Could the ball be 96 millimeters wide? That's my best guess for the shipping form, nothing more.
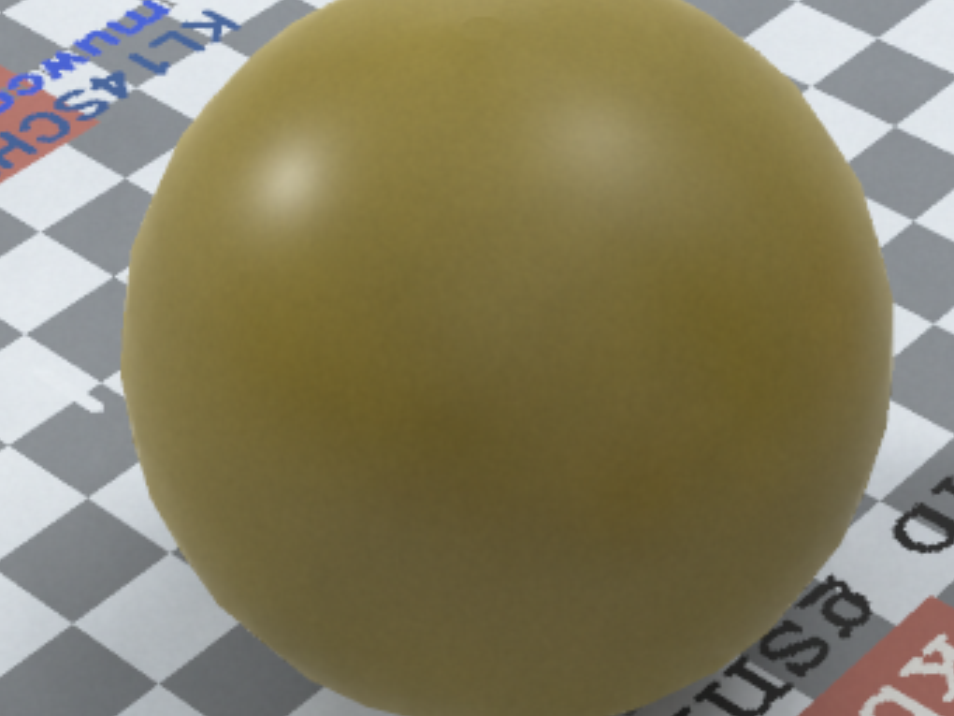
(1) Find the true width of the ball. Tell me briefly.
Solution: 70 millimeters
